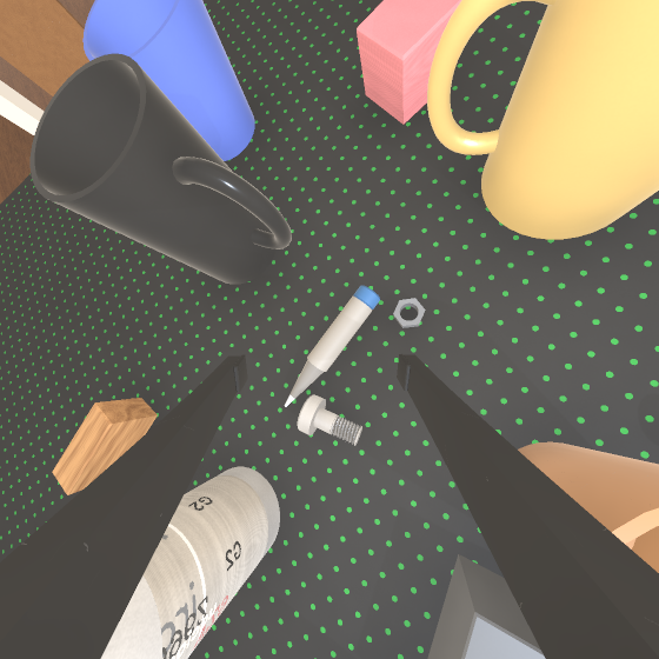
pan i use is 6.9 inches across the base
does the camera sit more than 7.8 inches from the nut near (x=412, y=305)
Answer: No.
